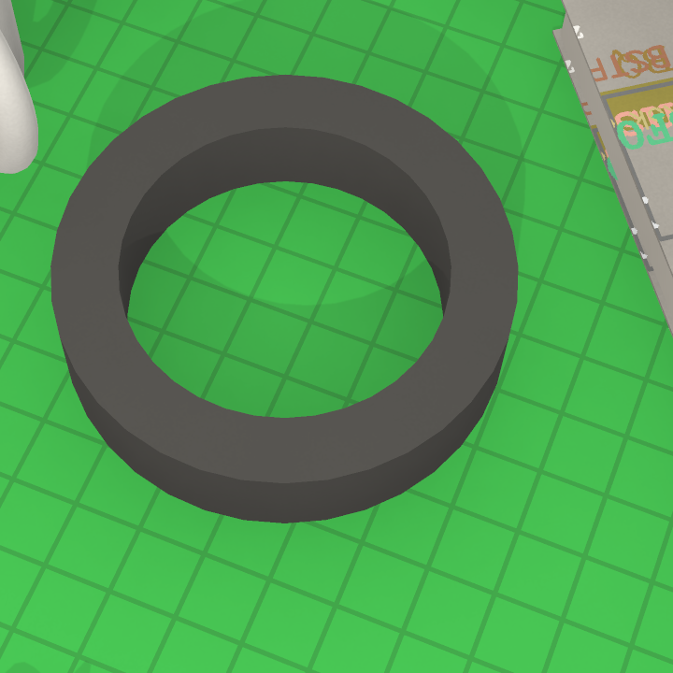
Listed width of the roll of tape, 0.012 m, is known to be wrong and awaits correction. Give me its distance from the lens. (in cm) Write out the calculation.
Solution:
Actual size ≈ 10.5 cm
Edge pixels: (54, 244), (505, 350)
Size in pixels = sqrt((505 - 54)^2 + (350 - 244)^2) = 463 px
Focal length ≈ 1680 px
Distance = focal length * actual size / size in pixels = 1680 * 10.5 / 463 = 38.1 cm
